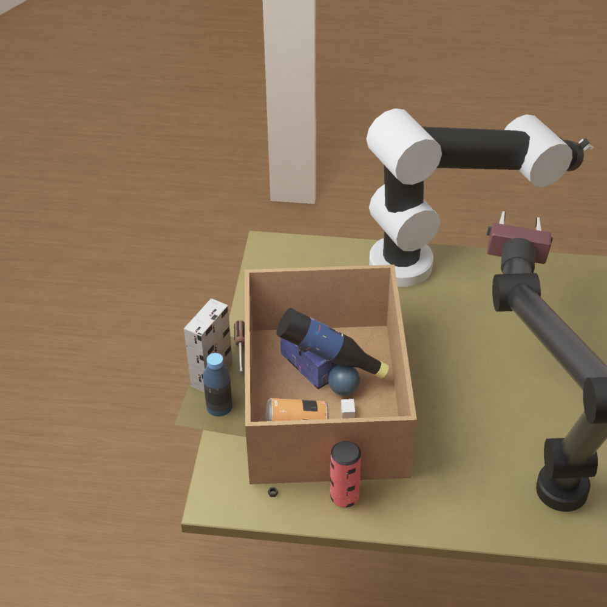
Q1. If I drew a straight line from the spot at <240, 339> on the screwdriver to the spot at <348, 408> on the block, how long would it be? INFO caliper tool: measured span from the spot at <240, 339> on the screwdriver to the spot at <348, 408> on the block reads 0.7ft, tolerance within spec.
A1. 0.7ft.

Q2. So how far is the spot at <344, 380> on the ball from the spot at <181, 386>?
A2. 2.8ft.

